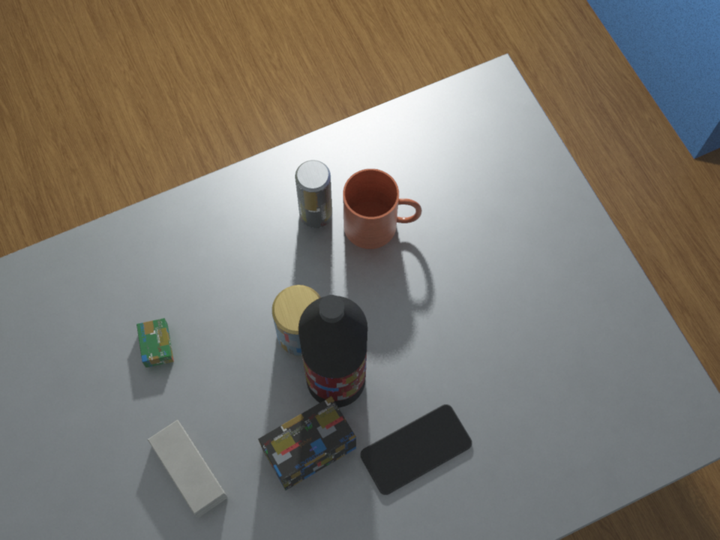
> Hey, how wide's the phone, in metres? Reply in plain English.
That'd be about 0.07 m.
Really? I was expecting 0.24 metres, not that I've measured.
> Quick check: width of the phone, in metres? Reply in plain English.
Around 0.07 m across.
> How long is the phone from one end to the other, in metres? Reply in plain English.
I'd put the phone at 0.15 m.
